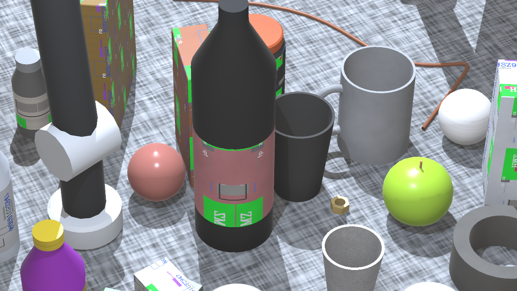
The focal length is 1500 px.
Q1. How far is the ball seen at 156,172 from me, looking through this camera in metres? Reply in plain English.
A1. Roughly 1.67 m from the viewpoint.

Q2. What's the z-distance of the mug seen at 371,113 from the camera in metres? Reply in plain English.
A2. That's 1.71 m.

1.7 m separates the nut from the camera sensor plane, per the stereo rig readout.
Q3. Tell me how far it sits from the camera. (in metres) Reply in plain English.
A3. The answer is 1.7 m.

